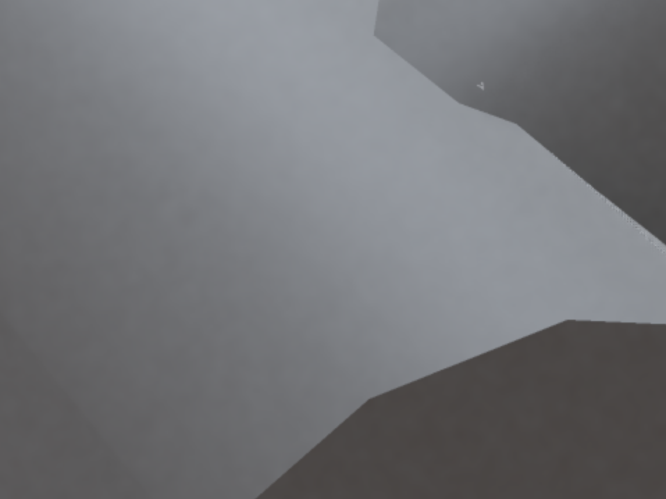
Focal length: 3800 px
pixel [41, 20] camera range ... 43.9 centimetres
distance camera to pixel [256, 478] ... 37.5 centimetres
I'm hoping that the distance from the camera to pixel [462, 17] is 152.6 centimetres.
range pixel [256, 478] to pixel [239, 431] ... 0.7 centimetres
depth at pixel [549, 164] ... 42.1 centimetres
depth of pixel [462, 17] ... 44.1 centimetres
